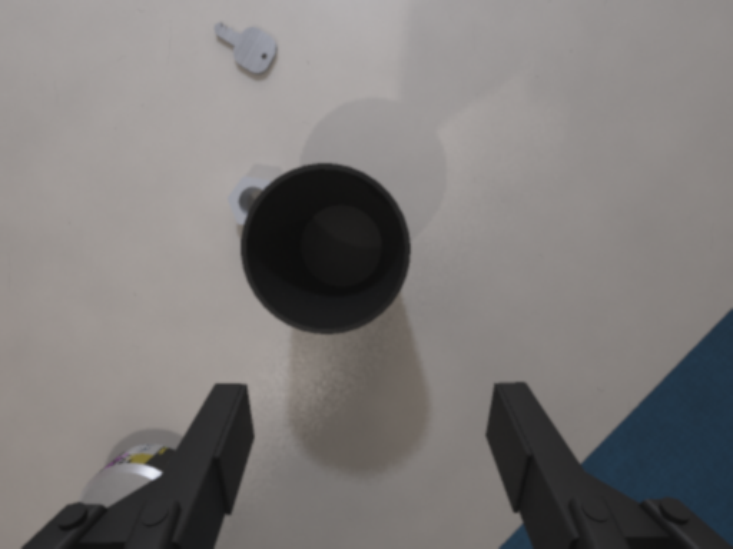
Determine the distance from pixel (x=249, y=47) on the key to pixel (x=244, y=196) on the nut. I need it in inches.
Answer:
4 inches
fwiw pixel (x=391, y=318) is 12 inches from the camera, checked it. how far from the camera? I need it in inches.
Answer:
12 inches
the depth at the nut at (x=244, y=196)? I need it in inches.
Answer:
11.5 inches
